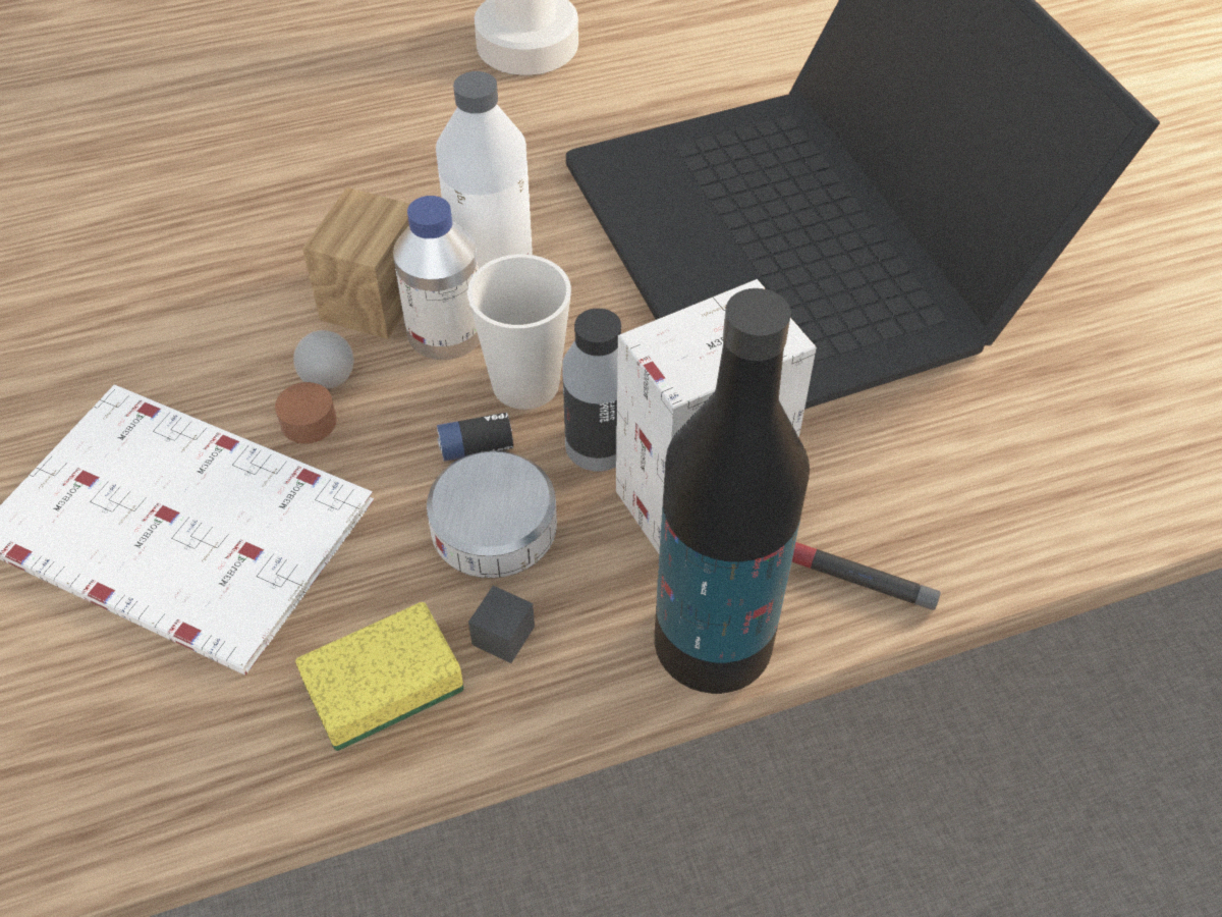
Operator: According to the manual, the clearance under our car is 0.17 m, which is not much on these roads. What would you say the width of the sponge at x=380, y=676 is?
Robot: It measures about 0.061 m.
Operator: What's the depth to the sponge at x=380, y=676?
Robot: I'd say 0.786 m.
